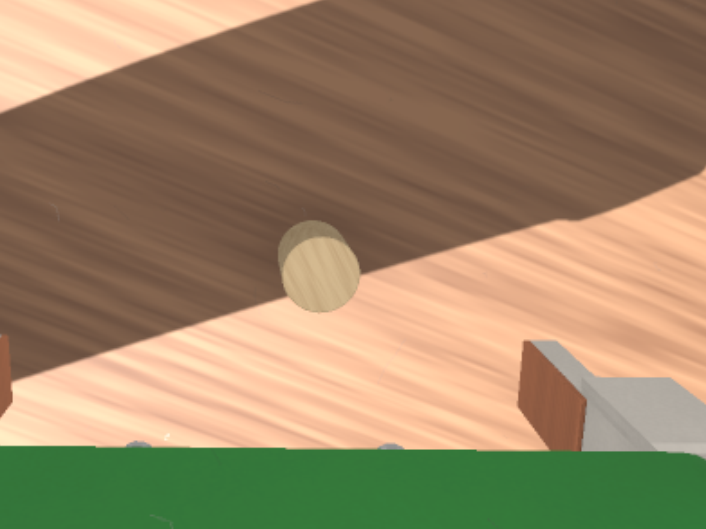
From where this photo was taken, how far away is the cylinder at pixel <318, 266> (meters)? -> 0.236 metres
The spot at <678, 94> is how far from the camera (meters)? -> 0.276 metres
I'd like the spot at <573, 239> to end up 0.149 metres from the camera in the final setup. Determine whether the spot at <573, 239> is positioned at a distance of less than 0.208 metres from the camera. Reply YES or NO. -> NO
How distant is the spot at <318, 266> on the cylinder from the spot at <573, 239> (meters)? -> 0.113 metres
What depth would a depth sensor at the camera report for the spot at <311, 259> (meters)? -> 0.235 metres
